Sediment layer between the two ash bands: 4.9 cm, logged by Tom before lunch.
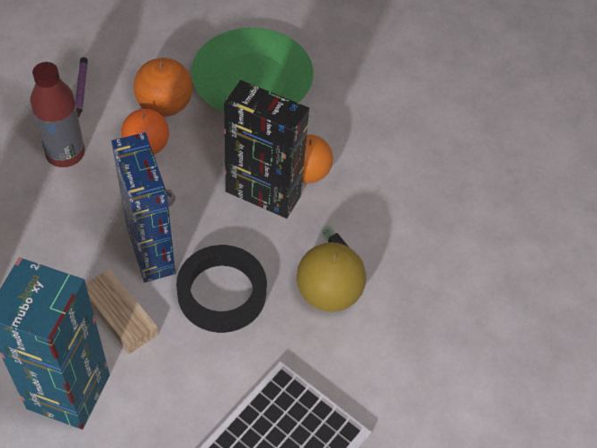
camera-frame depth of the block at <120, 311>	107.2 cm.
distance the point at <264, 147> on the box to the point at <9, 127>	38.5 cm.
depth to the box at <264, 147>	108.8 cm.
